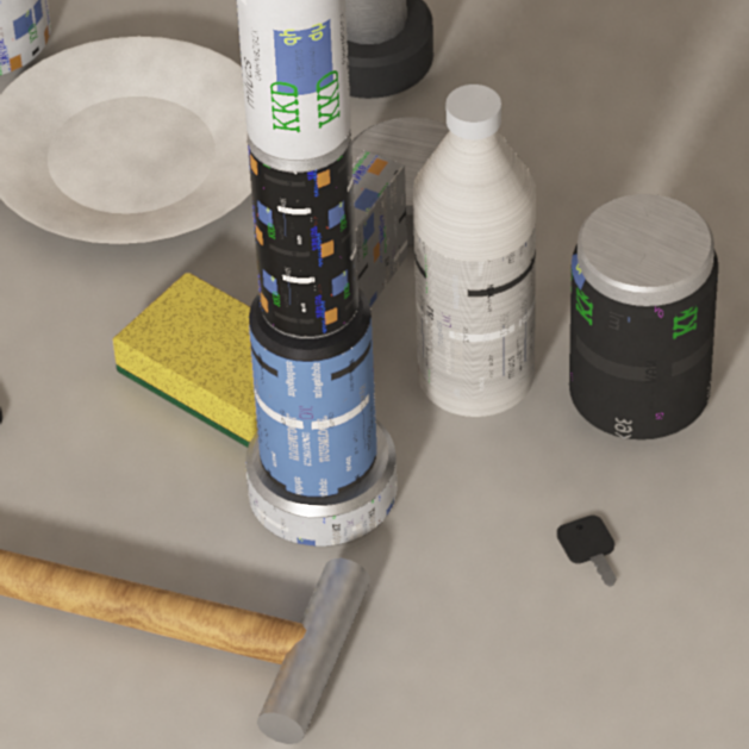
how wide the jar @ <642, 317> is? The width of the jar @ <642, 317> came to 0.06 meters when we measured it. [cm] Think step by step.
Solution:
Physical size ≈ 6.0 cm (as stated)
There's nothing to calculate: the width is 6.0 cm.
